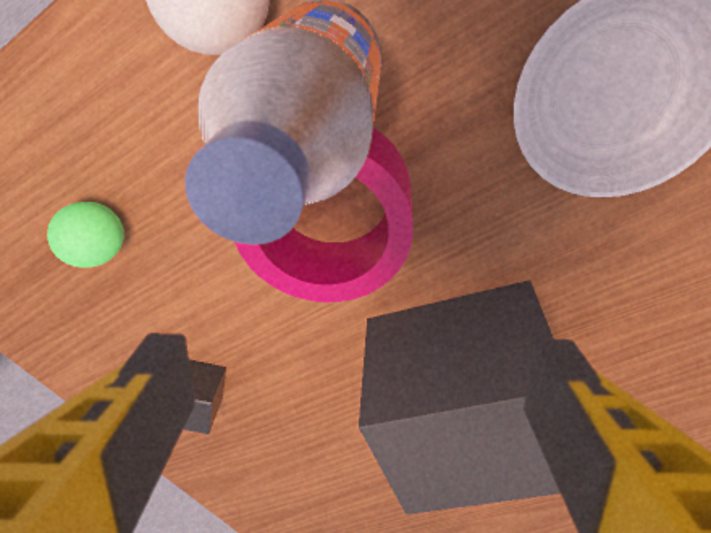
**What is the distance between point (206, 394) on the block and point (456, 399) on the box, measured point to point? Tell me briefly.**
The distance is about 20.2 cm.

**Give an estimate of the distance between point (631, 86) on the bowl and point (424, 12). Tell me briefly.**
Just about 11.9 cm.

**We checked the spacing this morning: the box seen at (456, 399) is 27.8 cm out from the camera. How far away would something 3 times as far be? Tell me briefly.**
It works out to 83.4 cm.

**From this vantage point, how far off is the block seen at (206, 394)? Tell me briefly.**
It's 38.1 cm away.

